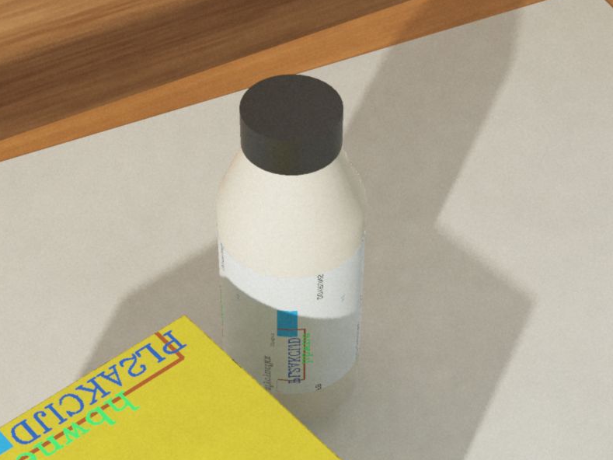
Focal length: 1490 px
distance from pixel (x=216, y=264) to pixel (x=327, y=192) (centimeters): 12
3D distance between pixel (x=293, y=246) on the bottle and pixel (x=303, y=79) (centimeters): 5
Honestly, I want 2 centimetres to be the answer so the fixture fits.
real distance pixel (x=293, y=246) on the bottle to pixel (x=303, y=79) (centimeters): 5
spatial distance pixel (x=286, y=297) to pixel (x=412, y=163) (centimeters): 15
